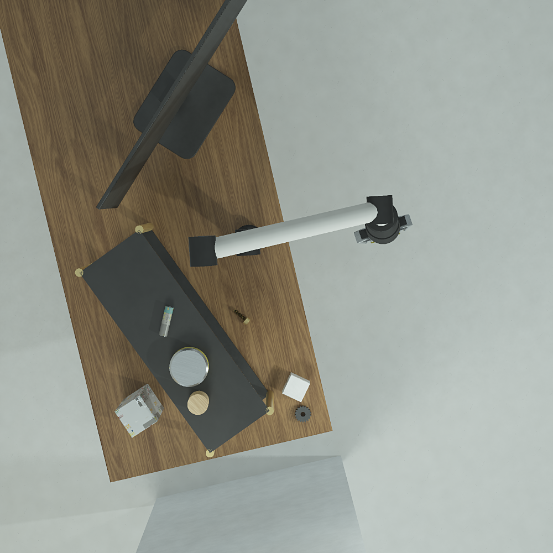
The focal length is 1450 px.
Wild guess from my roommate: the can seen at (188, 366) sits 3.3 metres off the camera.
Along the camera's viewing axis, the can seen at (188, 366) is 3.15 metres out.
